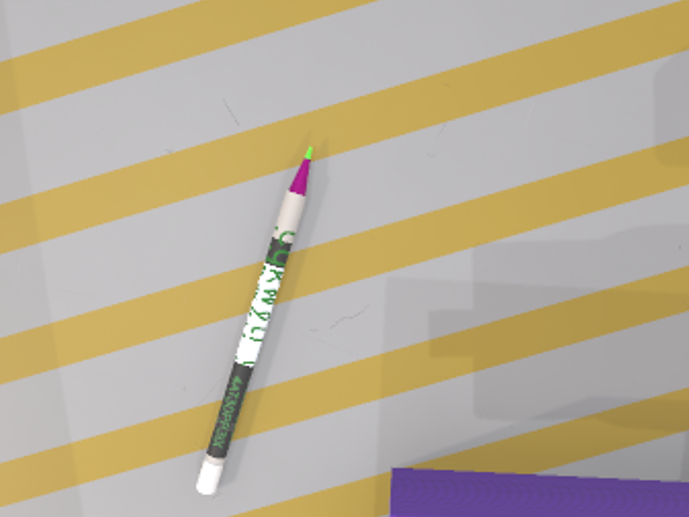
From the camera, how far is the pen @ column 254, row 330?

around 326mm

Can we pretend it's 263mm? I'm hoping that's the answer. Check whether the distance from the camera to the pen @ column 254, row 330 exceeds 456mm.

nope

